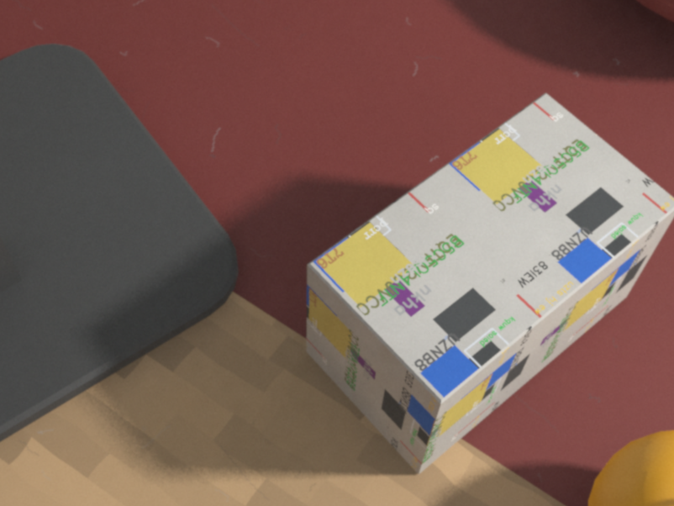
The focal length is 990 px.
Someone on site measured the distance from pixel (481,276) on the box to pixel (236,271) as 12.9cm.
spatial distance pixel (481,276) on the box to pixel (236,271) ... 12.9cm
